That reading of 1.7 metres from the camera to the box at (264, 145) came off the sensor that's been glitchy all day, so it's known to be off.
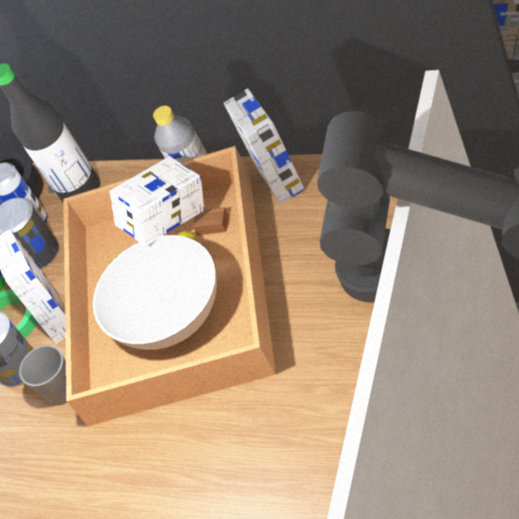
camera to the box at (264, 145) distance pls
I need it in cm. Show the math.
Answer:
True span ≈ 18.8 cm
Endpoints: (239, 94), (290, 197)
Span in pixels = √((290 − 239)² + (197 − 94)²) = 115 px
Focal length ≈ 1430 px
Depth = focal length × true span / span in pixels = 1430 × 18.8 / 115 = 233.8 cm
